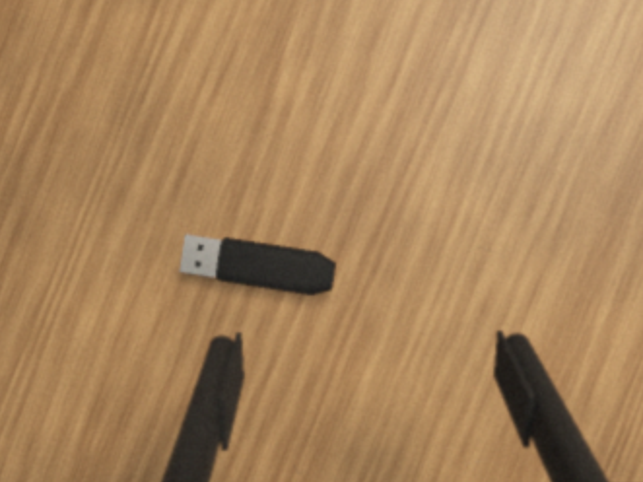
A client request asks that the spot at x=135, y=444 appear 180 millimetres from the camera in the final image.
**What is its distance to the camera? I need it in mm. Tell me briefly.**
Maybe 224 millimetres.

